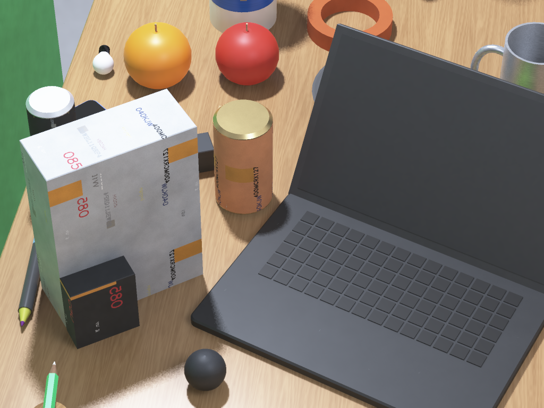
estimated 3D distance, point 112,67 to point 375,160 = 0.4 m
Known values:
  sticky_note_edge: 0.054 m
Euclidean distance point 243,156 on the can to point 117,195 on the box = 0.2 m
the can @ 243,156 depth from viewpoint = 1.65 m
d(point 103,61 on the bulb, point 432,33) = 0.43 m
